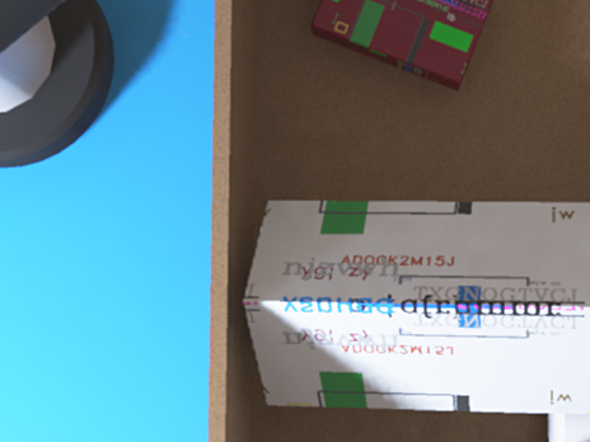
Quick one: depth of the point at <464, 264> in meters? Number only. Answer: 0.581
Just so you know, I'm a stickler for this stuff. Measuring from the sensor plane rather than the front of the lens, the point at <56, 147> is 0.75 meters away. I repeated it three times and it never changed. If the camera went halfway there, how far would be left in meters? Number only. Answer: 0.375
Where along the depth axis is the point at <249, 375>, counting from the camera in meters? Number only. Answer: 0.735
